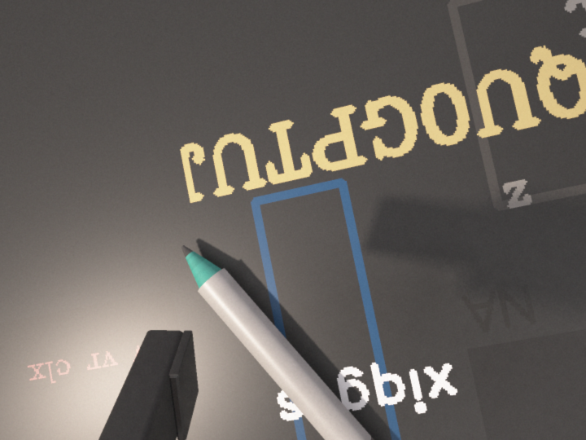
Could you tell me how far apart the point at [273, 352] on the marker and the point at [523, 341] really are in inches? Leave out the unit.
3.8
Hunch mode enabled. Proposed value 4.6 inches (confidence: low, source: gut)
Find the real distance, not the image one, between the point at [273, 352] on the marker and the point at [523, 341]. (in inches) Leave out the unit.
3.8
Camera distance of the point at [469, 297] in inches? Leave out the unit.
7.3
